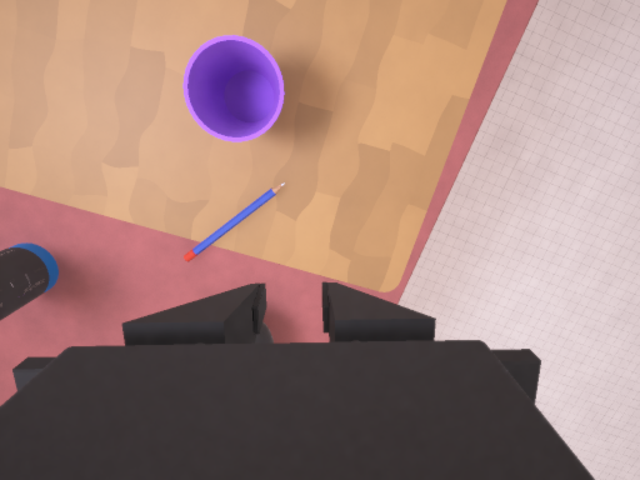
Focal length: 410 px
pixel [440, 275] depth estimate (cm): 120
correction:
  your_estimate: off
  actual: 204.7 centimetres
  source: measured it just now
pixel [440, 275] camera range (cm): 204.7
